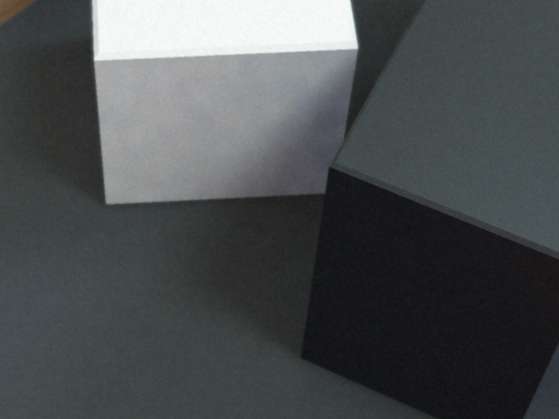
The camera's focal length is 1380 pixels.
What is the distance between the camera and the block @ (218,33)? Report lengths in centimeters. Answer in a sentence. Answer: It's 27.8 centimetres away.
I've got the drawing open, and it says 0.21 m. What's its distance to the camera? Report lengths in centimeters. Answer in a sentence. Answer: You said it's 21 centimetres.
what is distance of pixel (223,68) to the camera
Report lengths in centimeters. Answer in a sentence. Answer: It's 21.2 centimetres away.
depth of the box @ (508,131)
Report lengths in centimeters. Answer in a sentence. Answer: The depth is 18.5 centimetres.
